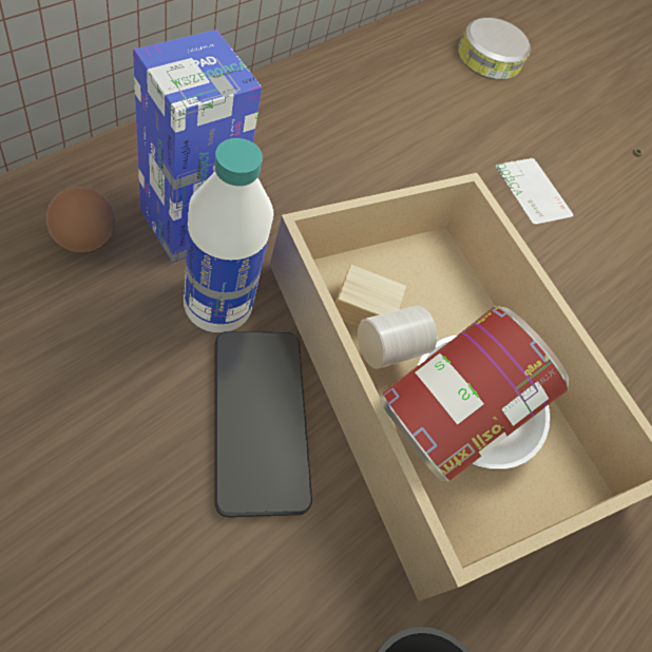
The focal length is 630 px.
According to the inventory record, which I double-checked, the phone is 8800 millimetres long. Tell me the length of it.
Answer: It looks closer to 147 millimetres, so I'd double-check that 8800 millimetres.
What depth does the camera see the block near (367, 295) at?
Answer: 549 millimetres
